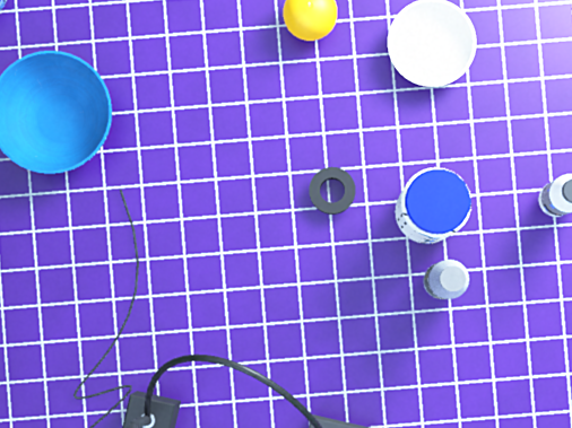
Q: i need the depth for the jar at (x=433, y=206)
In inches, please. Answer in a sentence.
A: The camera is separated from the jar at (x=433, y=206) by 45.7in.
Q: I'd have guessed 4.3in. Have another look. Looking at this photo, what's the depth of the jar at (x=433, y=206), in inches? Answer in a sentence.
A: In camera coordinates, the jar at (x=433, y=206) has a depth of 45.7in.
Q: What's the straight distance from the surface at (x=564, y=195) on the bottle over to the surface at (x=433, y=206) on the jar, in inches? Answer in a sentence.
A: Taking depth into account, the surface at (x=564, y=195) on the bottle and the surface at (x=433, y=206) on the jar are 6.4in apart.
